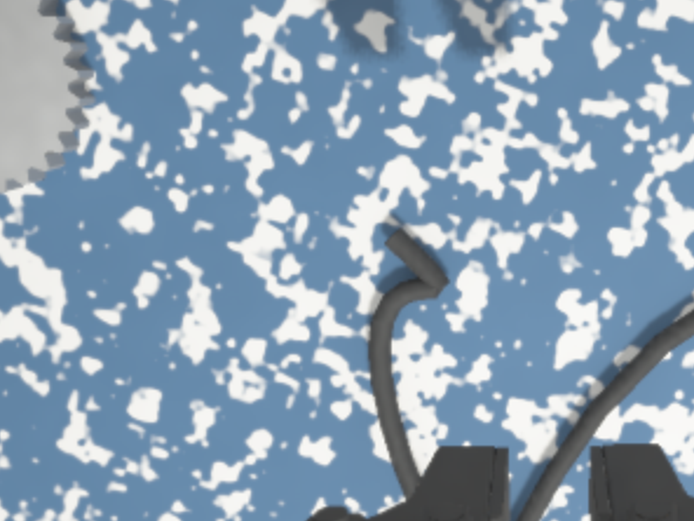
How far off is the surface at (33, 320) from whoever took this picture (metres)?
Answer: 0.259 m
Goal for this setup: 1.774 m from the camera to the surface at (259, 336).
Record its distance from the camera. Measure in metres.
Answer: 0.247 m
